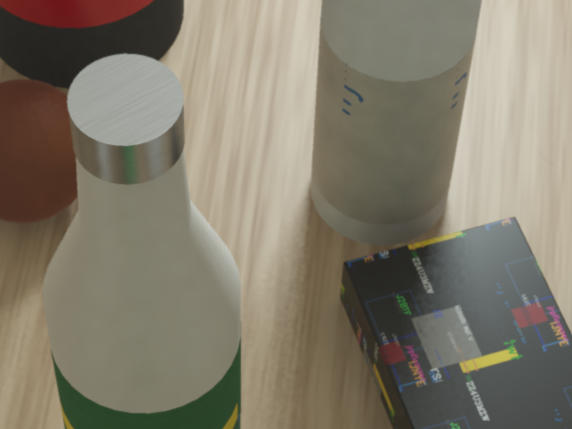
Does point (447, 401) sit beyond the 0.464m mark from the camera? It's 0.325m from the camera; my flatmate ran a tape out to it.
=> no
